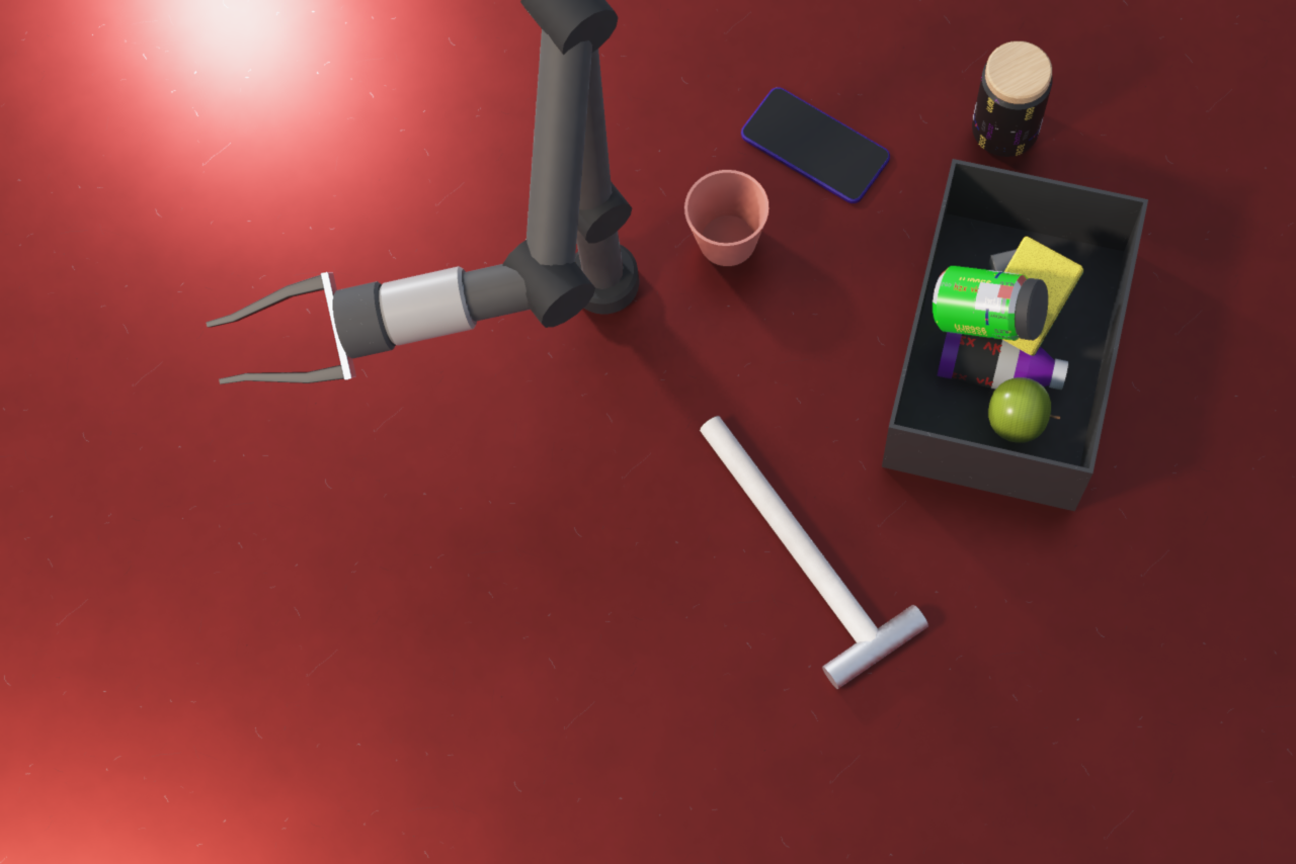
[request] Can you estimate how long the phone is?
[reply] about 0.5 ft
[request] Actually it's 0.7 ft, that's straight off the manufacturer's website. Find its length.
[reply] 0.7 ft
